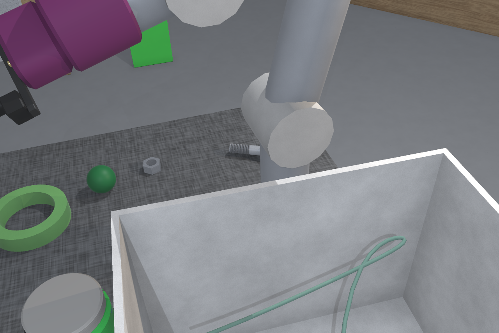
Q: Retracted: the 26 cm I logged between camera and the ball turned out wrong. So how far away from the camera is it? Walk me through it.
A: True span ~ 4.2 cm
Endpoints: (86, 179), (115, 179)
Span in the image = 115 - 86 = 29 px
Focal length ~ 480 px
Distance = focal length * true span / span in the image = 480 * 4.2 / 29 = 69.5 cm
